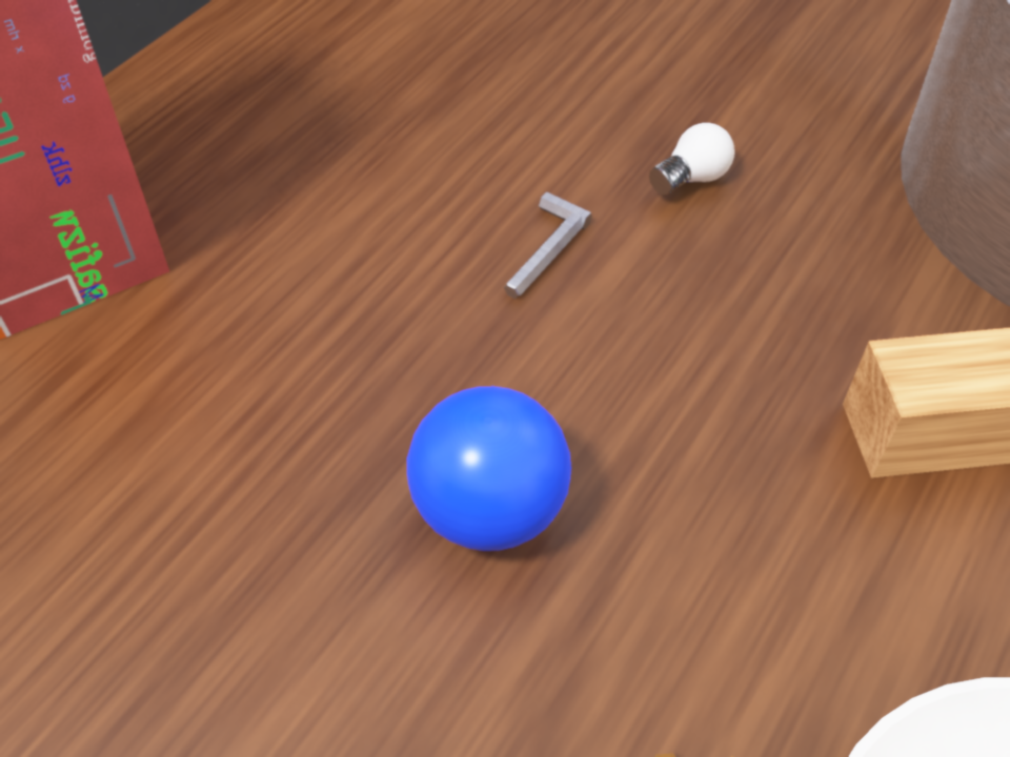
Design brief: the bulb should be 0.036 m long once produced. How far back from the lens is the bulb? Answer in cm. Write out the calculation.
Physical size: about 4.1 cm
Edge pixels: (663, 194), (726, 131)
Apparent size = sqrt((726 - 663)^2 + (194 - 131)^2) = 89 px
Focal length: about 1100 px
Depth = focal length * physical size / apparent size = 1100 * 4.1 / 89 = 50.7 cm
